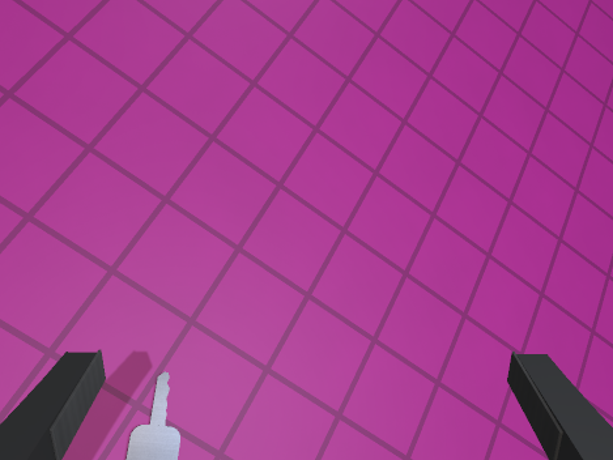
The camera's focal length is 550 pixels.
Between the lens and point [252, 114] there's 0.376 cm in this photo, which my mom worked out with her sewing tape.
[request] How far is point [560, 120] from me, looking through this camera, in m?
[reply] 0.487 m
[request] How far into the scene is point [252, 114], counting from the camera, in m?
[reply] 0.376 cm can't be right. It looks like about 0.376 m.
